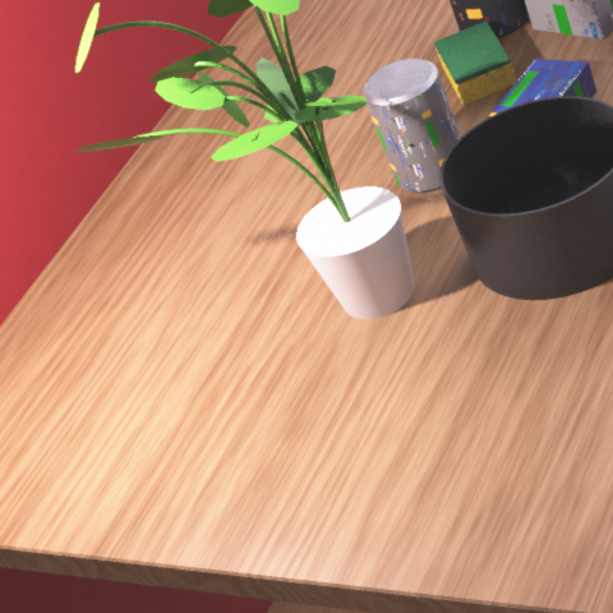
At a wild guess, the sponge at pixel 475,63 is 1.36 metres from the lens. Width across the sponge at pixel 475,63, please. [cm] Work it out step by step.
Distance ≈ 172.3 cm
Endpoints: (448, 74), (505, 51)
Span in the image = √((505 - 448)² + (74 - 51)²) = 61 px
Focal length ≈ 1690 px
Physical span = distance · span in the image / focal length = 172.3 · 61 / 1690 = 6.2 cm
